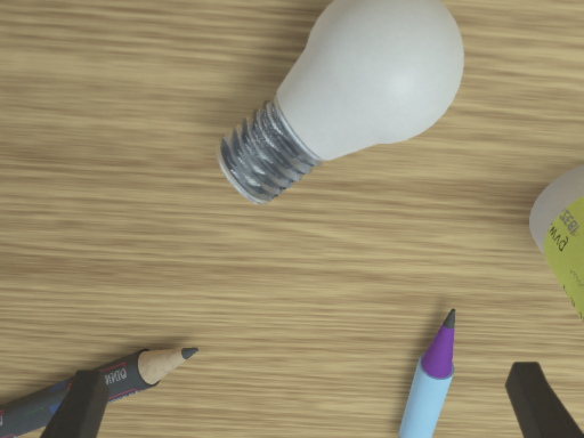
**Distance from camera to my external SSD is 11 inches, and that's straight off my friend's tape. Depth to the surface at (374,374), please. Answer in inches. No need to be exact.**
around 10 inches

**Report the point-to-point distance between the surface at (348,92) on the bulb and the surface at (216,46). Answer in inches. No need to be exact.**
around 2 inches

